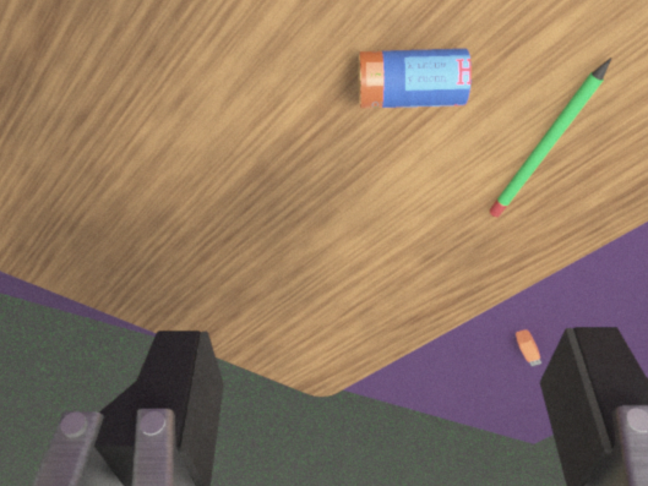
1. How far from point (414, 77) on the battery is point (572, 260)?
0.202 meters
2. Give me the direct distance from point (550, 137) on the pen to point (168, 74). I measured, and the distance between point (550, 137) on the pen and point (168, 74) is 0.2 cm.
Roughly 0.2 meters. The 0.2 cm figure must have the wrong number or unit.
